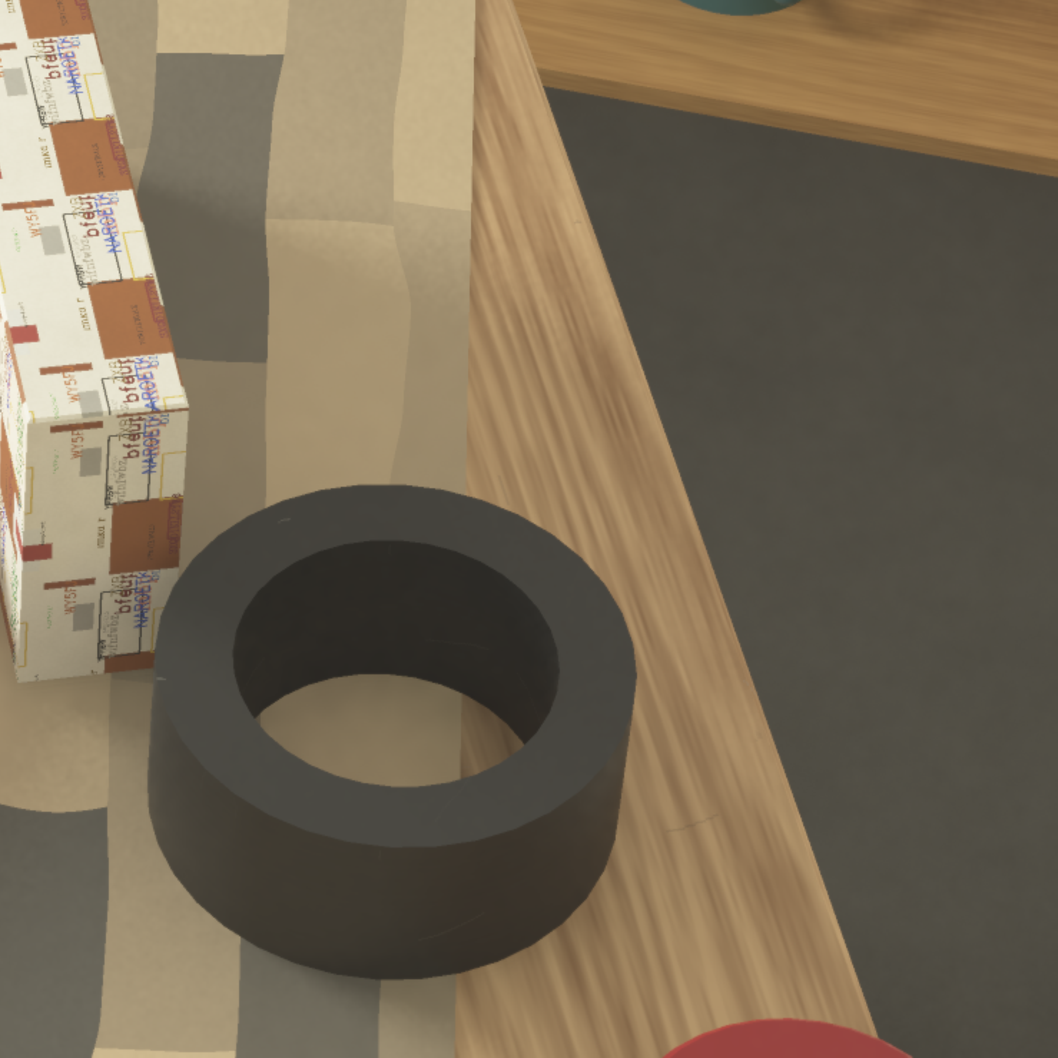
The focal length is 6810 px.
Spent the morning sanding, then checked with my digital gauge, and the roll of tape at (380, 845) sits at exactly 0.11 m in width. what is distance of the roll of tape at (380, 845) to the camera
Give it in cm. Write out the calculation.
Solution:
True size = 11.0 cm, as given
Edge pixels: (152, 702), (624, 761)
Size in the image = √((624 − 152)² + (761 − 702)²) = 476 px
Distance from the camera = focal length × true size ÷ size in the image = 6810 × 11.0 ÷ 476 = 157.4 cm
